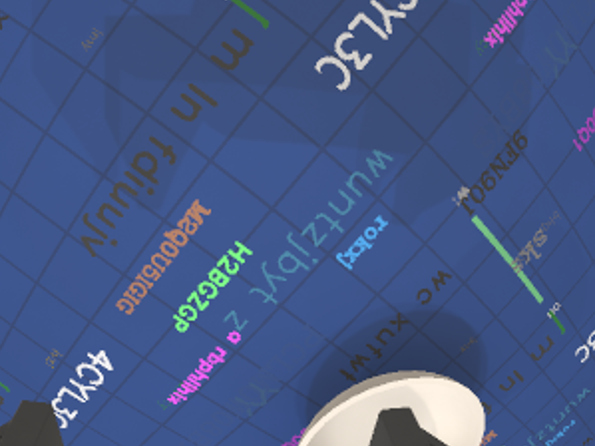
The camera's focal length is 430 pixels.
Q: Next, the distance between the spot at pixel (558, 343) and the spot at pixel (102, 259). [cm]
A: About 21.3 cm
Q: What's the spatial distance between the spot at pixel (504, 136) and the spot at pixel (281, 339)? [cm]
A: About 11.7 cm
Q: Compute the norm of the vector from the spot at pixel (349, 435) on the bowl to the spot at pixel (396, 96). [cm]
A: About 14.3 cm
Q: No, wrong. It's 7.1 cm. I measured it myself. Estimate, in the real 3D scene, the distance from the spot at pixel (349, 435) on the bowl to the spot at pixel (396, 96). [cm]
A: 7.1 cm
